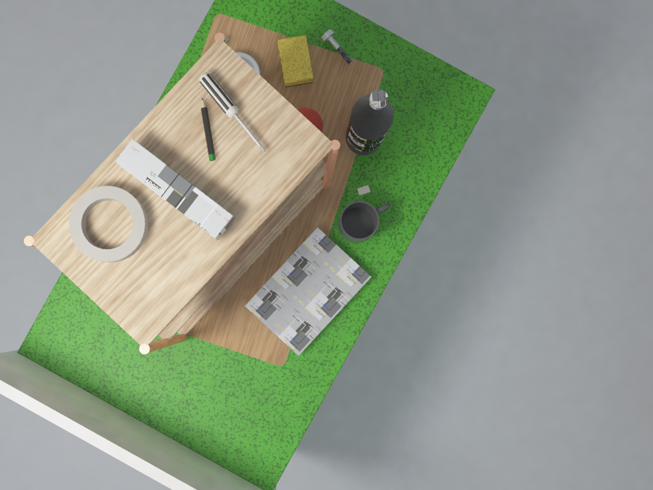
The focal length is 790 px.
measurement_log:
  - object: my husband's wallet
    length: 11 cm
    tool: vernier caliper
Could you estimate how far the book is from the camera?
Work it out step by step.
Actual size: about 21.1 cm
Edges: (272, 330), (344, 252)
Apparent size = sqrt((344 - 272)^2 + (330 - 252)^2) = 106 px
Depth = focal length * actual size / apparent size = 790 * 21.1 / 106 = 157.3 cm
